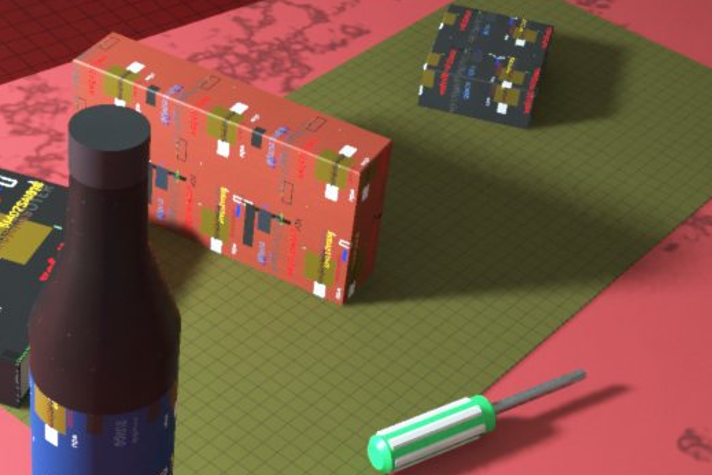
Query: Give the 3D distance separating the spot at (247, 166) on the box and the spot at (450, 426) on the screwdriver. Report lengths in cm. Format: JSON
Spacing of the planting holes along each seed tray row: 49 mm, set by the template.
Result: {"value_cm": 18}
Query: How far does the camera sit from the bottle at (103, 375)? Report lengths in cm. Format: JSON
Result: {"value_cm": 61.6}
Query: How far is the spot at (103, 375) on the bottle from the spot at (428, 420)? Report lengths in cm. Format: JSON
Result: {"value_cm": 21.6}
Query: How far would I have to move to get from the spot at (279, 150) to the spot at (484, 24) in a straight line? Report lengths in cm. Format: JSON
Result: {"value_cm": 28.5}
